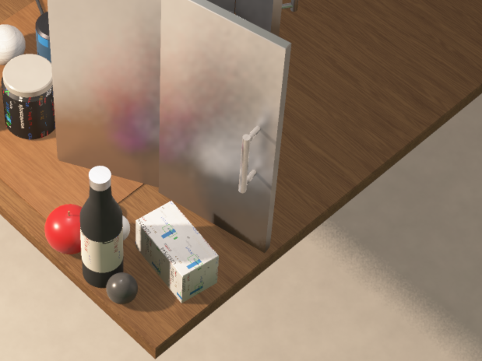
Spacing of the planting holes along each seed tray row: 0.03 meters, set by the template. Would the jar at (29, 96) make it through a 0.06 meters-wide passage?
no

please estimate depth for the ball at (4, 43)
About 2.53 meters from the camera.

